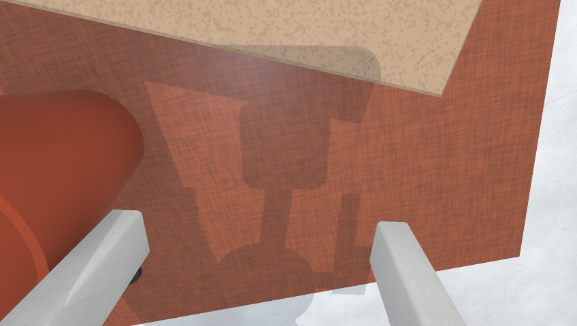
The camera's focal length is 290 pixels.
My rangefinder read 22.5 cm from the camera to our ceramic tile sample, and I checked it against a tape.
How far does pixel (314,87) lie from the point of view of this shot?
14.1 cm

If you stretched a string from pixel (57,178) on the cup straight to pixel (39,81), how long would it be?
8.5 cm

